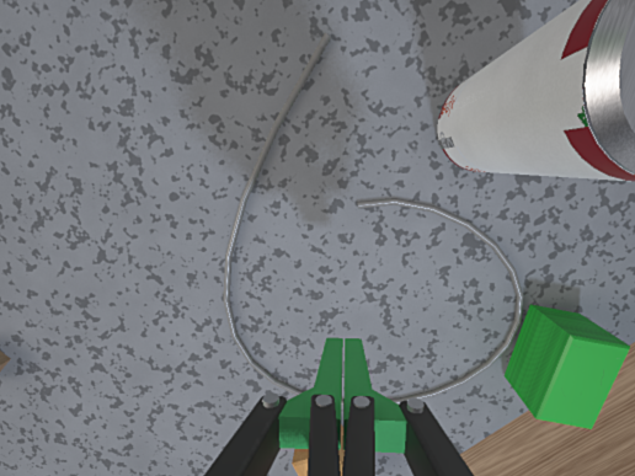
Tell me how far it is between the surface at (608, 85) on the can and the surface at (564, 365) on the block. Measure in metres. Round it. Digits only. 0.17
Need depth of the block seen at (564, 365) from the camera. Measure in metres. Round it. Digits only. 0.18
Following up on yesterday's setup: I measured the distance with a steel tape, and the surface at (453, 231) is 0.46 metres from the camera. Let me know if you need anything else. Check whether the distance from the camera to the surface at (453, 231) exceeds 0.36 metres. yes
